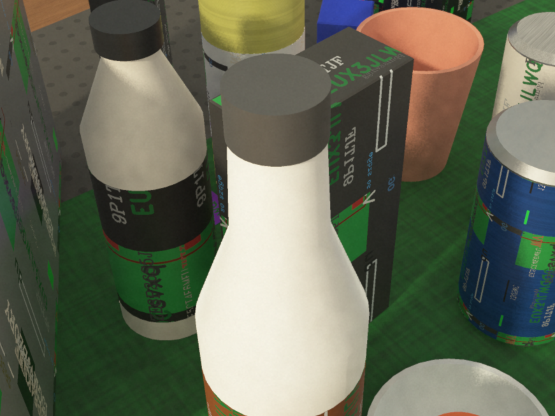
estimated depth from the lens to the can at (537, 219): 369 mm.
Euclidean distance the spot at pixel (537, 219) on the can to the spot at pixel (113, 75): 202 mm.
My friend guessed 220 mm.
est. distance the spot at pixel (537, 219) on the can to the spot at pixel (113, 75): 202 mm.
